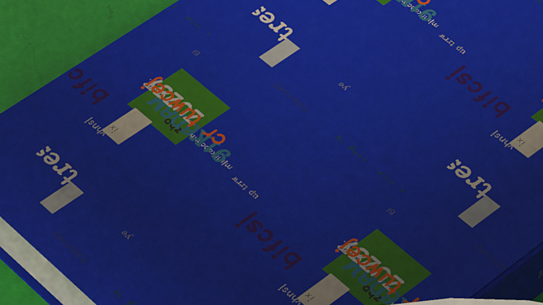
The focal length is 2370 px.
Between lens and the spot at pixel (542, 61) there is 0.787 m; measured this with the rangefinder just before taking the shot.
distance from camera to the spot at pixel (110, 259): 0.733 m
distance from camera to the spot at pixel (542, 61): 0.787 m
